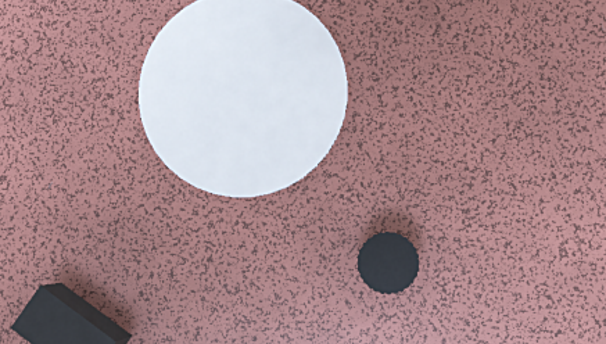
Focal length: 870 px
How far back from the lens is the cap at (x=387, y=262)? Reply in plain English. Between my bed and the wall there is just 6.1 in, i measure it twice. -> I'd say 14.8 in.
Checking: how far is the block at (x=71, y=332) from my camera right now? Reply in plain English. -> Depth: 14.9 in.
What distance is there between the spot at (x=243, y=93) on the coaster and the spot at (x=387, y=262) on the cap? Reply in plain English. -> Approximately 4.1 in.
